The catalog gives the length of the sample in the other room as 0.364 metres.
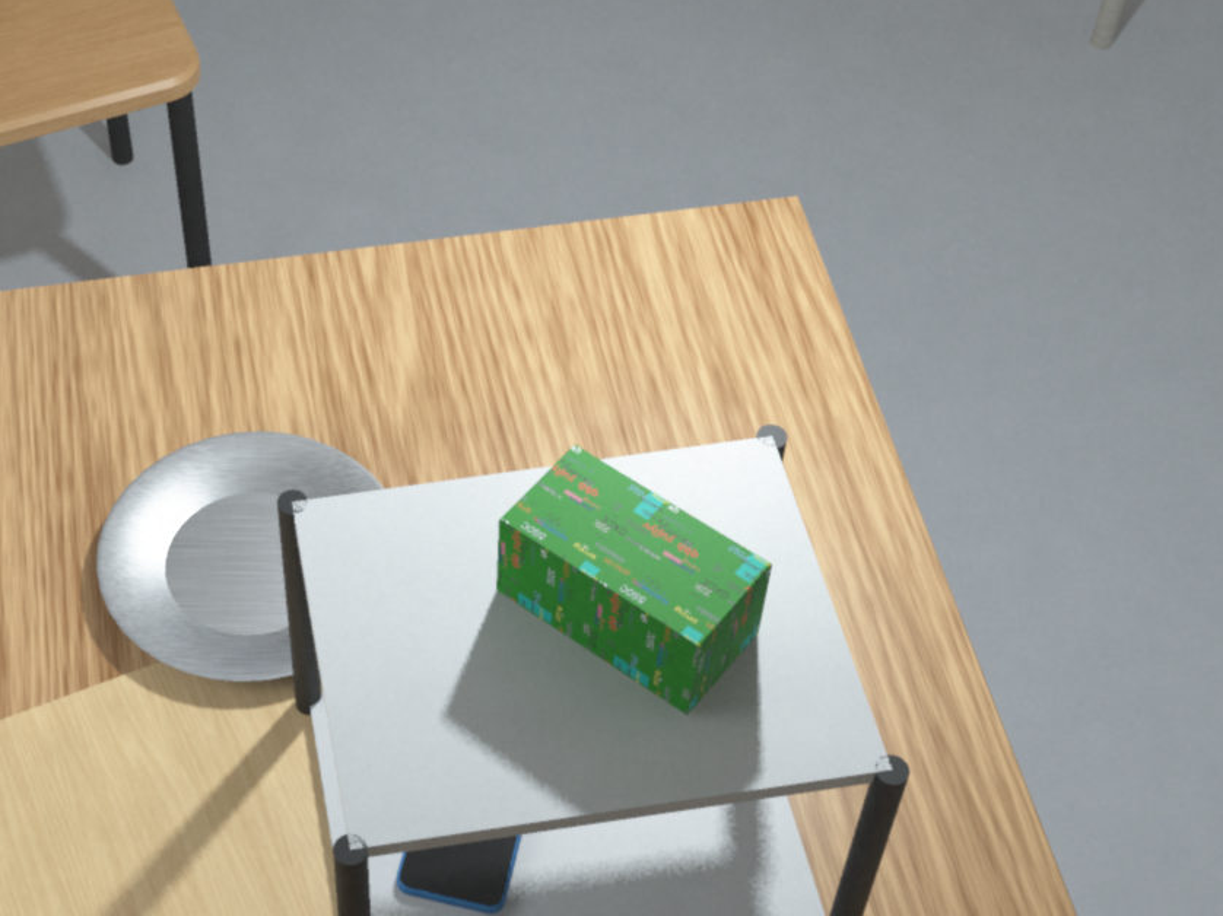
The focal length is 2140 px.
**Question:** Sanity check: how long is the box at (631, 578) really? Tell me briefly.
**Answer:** Somewhere around 0.146 metres.

